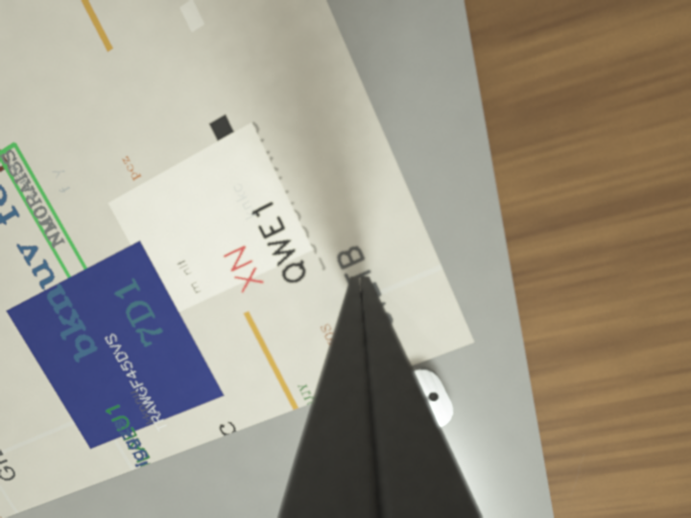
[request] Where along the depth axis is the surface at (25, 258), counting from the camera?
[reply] 10.9 cm.
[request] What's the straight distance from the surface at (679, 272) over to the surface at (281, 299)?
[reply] 13.1 cm.
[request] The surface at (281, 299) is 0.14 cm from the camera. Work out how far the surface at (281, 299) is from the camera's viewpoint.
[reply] I think there's been a mix-up: it looks like 10.2 cm, not 0.14 cm.
